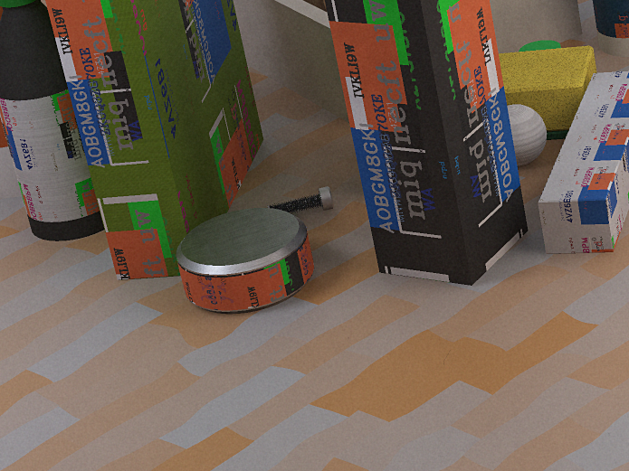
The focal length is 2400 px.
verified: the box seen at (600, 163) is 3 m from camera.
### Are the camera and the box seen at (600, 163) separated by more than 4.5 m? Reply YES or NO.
NO

